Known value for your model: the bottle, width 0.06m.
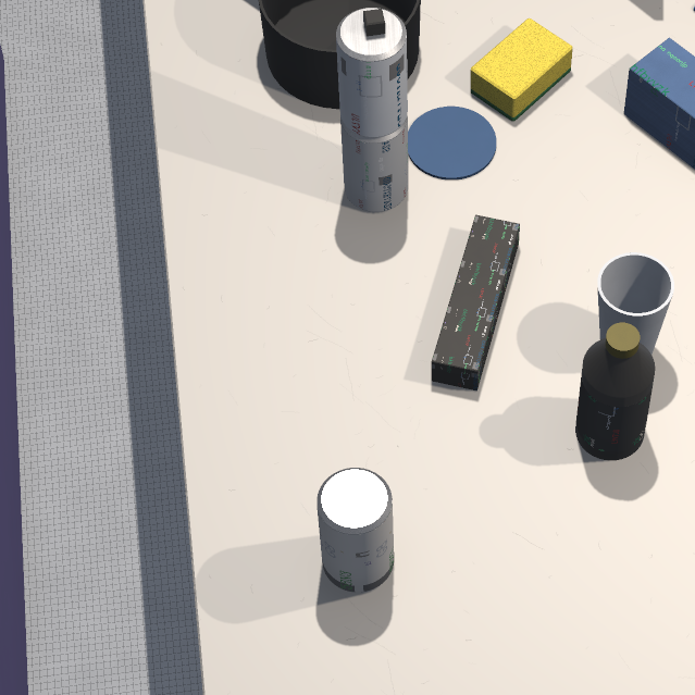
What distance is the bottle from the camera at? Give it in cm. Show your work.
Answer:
True size = 6.0 cm (your figure)
Opposite edges: (579, 387), (651, 395)
Size in the image = sqrt((651 - 579)**2 + (395 - 387)**2) = 72 px
Focal length ~ 2130 px
Distance = focal length * true size / size in the image = 2130 * 6.0 / 72 = 177.5 cm
